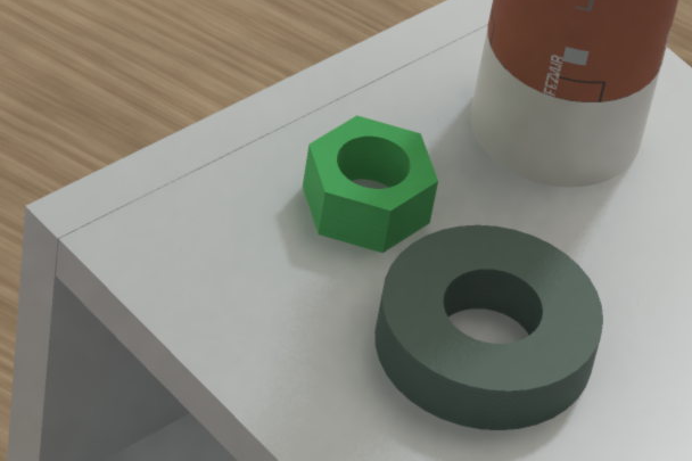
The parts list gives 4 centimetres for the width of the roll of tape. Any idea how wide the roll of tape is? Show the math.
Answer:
Real span = 4.0 cm (from the question)
Answer: 4.0 cm
